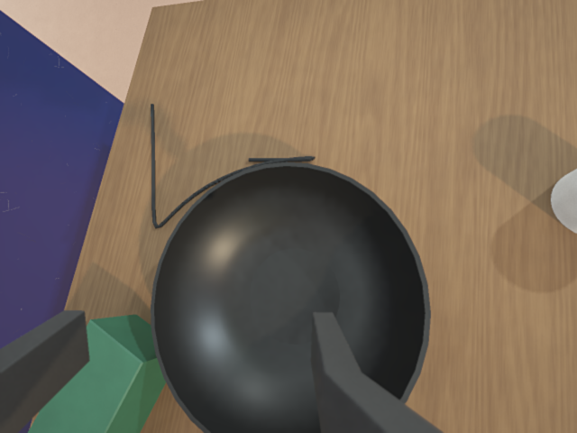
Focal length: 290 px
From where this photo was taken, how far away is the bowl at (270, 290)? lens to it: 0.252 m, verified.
0.252 m
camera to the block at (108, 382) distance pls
0.219 m
